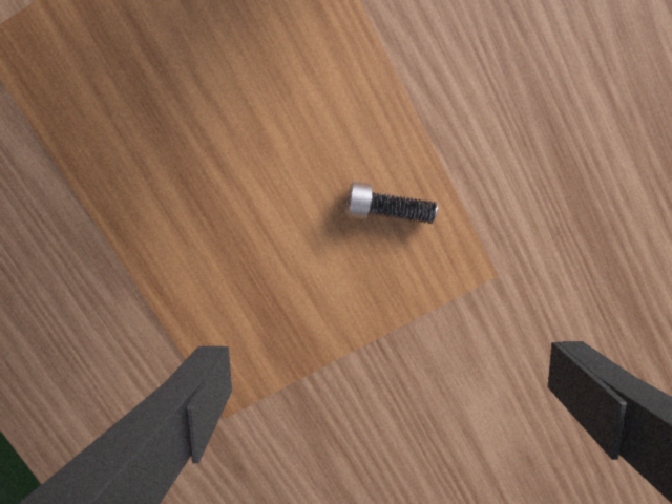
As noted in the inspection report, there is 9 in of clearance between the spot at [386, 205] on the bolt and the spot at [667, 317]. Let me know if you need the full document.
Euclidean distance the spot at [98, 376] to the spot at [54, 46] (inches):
9
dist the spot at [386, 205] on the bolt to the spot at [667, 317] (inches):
9
